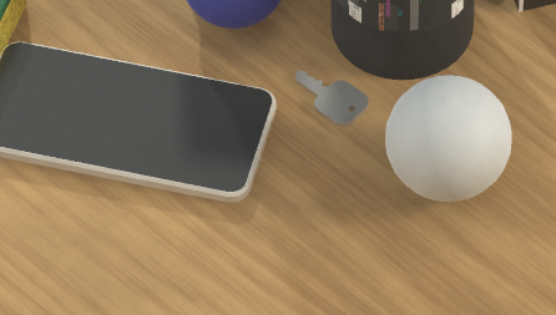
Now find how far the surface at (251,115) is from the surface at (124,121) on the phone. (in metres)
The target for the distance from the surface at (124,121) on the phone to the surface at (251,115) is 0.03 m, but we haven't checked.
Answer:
0.07
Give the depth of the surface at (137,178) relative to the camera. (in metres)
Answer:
2.24
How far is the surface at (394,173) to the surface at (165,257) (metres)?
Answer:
0.13
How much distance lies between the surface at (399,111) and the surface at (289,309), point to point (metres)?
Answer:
0.12
